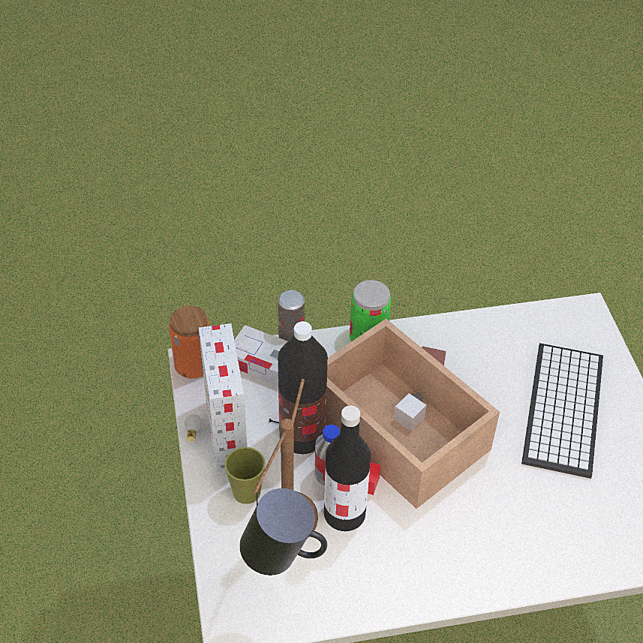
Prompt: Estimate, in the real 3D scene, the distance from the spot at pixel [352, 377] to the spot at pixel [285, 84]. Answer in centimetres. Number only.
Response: 225

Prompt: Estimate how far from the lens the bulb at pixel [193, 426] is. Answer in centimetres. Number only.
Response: 204

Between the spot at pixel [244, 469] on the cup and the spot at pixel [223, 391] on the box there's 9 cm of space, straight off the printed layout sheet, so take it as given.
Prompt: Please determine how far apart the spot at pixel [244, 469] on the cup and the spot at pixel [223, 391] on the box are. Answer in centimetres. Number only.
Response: 9

